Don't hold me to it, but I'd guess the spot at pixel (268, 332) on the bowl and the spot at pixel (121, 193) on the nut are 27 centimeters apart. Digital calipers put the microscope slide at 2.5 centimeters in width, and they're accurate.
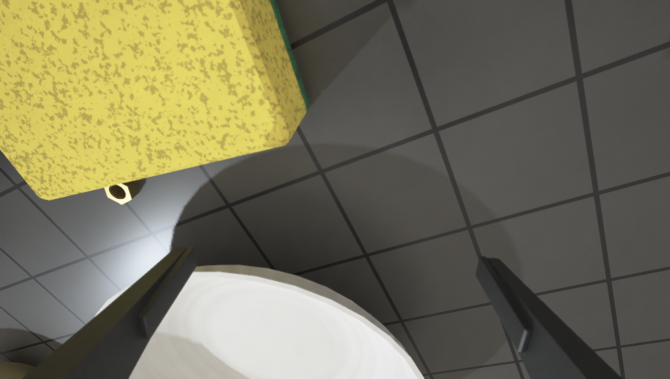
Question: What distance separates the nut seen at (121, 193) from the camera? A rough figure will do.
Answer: 18 centimeters.

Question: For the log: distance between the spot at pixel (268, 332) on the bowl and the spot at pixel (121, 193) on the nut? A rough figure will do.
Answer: 12 centimeters.

